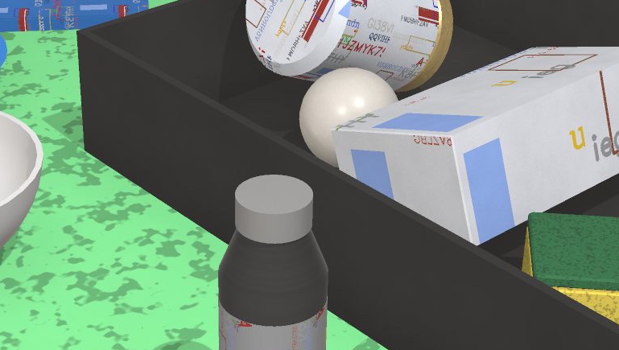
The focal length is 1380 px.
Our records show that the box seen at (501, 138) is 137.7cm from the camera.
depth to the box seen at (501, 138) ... 137.7cm
